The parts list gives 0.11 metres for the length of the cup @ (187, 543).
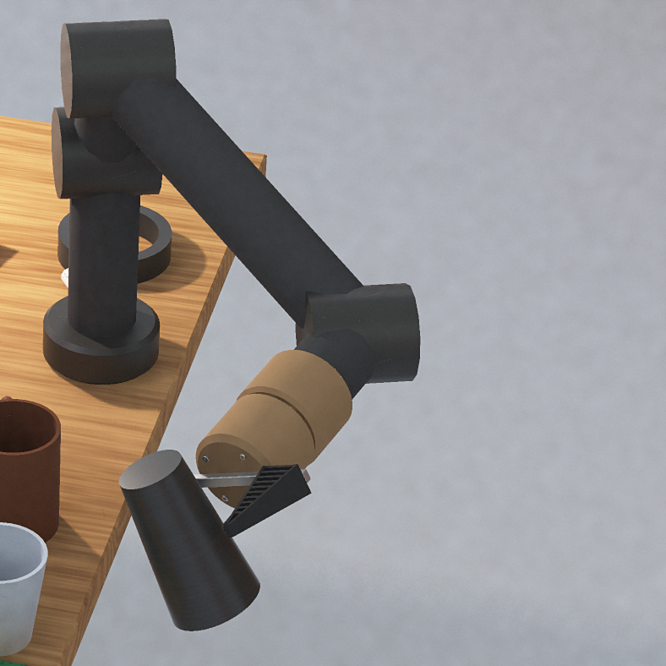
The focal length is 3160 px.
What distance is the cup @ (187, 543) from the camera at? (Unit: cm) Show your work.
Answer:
Actual size = 11.0 cm (as stated)
Edge pixels: (143, 456), (226, 621)
Apparent size = sqrt((226 - 143)^2 + (621 - 456)^2) = 185 px
Depth = focal length * actual size / apparent size = 3160 * 11.0 / 185 = 187.9 cm
